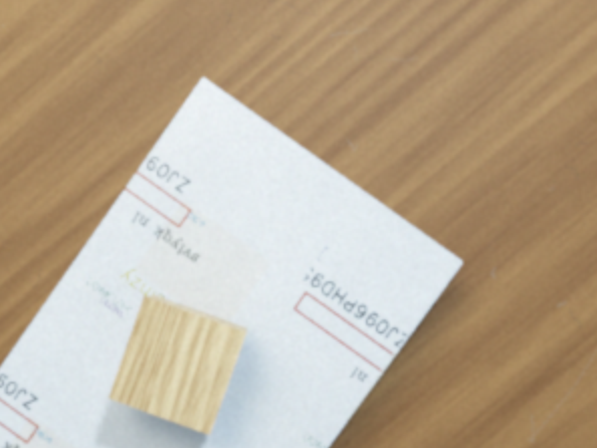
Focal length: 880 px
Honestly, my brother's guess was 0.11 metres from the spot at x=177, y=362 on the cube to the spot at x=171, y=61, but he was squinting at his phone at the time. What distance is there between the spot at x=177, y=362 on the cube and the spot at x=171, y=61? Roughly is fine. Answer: 0.14 metres.
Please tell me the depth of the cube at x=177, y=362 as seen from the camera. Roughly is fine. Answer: 0.3 metres.
